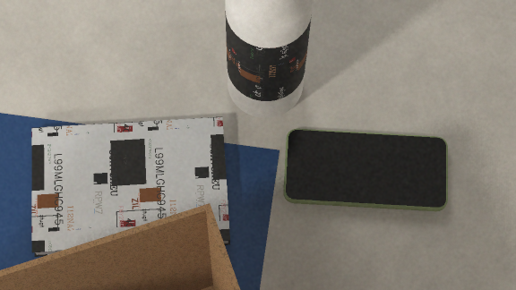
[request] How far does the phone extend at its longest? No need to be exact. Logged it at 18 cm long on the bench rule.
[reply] The span of the phone along its longest direction is 18 cm.
